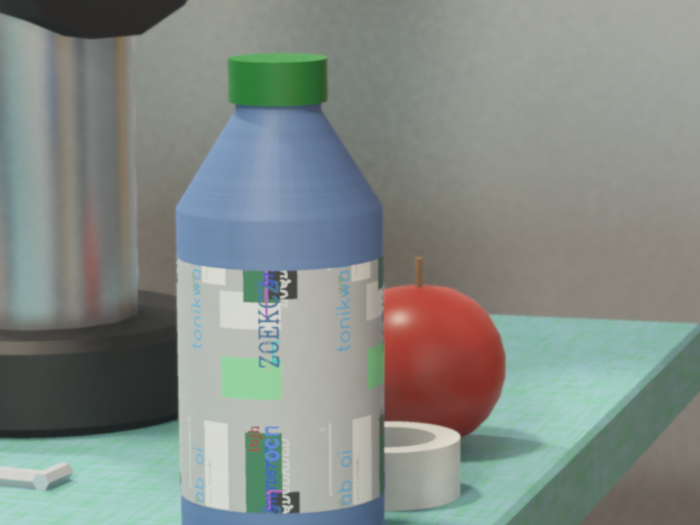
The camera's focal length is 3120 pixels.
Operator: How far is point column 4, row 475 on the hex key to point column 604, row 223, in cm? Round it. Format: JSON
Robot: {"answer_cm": 56}
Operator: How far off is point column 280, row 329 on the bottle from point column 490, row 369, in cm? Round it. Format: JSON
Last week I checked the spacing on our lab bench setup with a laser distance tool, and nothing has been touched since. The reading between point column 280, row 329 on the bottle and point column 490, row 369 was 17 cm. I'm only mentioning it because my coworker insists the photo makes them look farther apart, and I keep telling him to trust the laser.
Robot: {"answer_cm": 17}
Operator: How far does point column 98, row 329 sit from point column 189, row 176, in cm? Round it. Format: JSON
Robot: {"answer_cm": 48}
